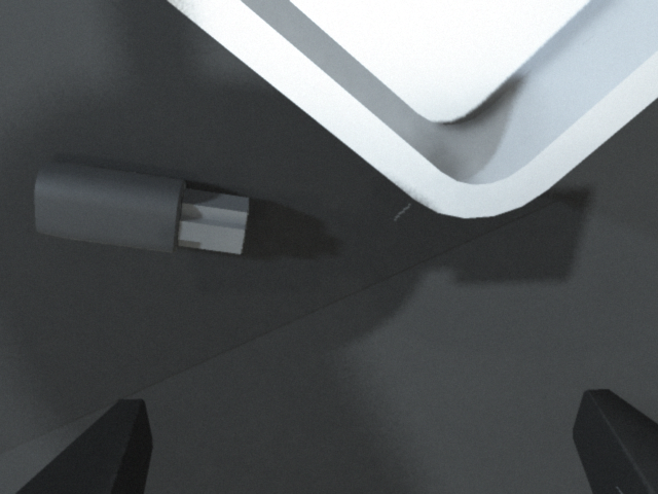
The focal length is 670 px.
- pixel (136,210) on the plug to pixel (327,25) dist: 5.7 cm
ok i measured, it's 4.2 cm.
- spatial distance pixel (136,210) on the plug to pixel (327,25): 4.2 cm
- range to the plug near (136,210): 10.8 cm
